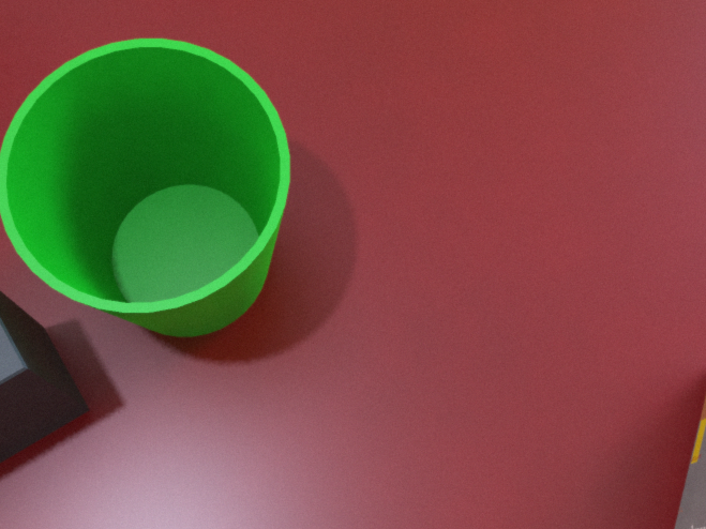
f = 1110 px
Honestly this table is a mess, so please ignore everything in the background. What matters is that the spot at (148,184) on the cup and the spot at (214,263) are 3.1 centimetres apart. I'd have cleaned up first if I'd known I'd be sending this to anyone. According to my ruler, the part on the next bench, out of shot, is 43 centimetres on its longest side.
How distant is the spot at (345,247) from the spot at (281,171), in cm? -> 7.4 centimetres
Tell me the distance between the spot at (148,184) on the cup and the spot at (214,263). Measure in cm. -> 3.1 centimetres
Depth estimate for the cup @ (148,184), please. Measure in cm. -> 33.2 centimetres
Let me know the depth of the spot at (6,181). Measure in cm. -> 26.5 centimetres
